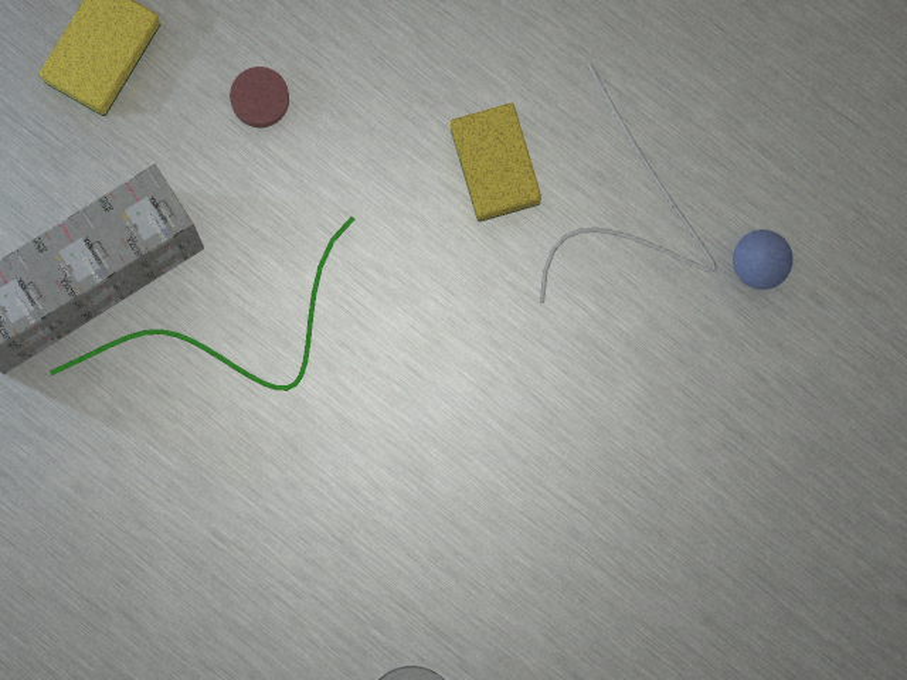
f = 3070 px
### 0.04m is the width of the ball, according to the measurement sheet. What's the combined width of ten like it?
That comes to 0.4m.

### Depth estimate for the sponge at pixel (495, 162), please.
The scene depth at the sponge at pixel (495, 162) is 2.09m.

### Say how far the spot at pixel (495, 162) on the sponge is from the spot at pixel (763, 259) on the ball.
In the real scene, the spot at pixel (495, 162) on the sponge and the spot at pixel (763, 259) on the ball are separated by 0.19m, point to point.

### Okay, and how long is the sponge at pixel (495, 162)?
Along its longest axis, the sponge at pixel (495, 162) measures 0.07m.

